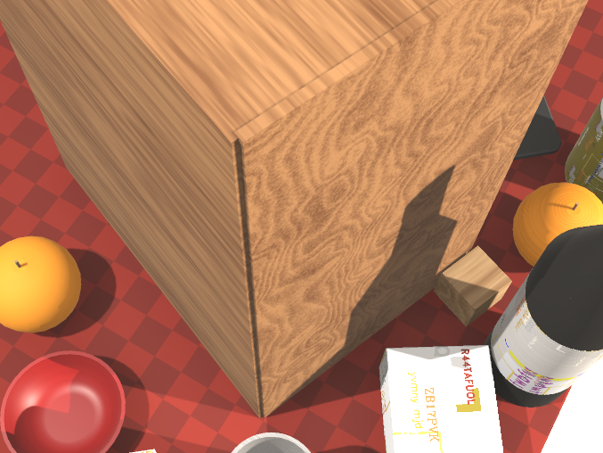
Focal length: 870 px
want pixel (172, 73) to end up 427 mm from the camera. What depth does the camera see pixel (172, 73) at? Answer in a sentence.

It's roughly 341 mm from the lens.

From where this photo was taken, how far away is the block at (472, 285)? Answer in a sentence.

The camera is 723 mm from the block at (472, 285).

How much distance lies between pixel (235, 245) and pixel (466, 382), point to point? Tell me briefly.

319 mm or so.

